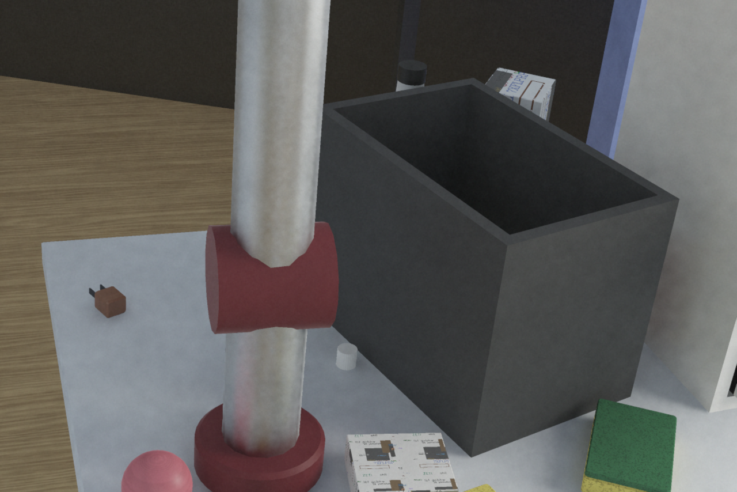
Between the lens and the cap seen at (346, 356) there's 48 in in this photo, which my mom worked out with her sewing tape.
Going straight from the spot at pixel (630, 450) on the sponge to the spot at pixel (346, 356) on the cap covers 12 in.
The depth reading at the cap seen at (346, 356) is 48 in.
